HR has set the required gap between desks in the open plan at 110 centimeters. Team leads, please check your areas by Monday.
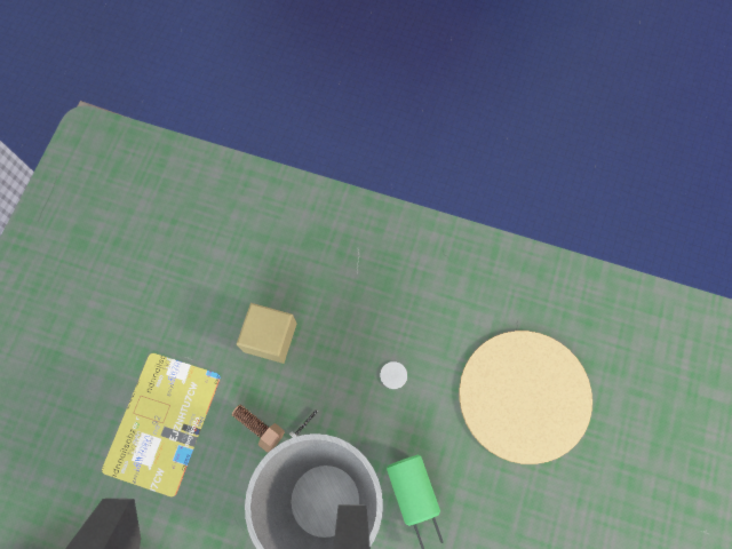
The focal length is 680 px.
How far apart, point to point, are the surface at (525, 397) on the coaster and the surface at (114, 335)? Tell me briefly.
Roughly 29.3 centimeters in a straight line.
